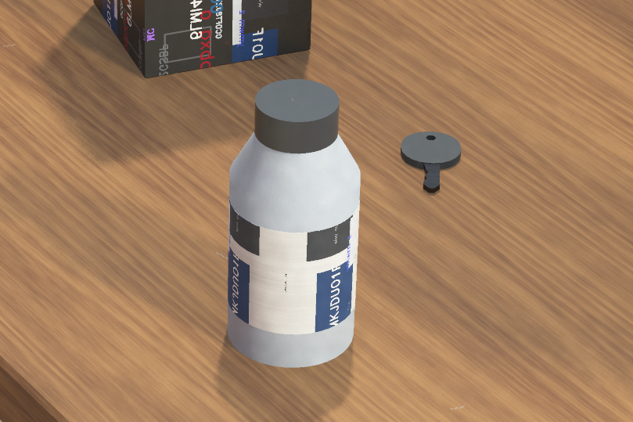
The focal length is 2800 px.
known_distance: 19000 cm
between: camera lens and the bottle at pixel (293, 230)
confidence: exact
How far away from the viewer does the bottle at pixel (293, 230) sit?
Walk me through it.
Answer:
19000 cm can't be right, so I'll go by the picture.
Physical span ≈ 10.7 cm
Edges: (290, 367), (297, 79)
Apparent span = √((297 − 290)² + (367 − 79)²) = 288 px
Distance = focal length × physical span / apparent span = 2800 × 10.7 / 288 = 104.0 cm
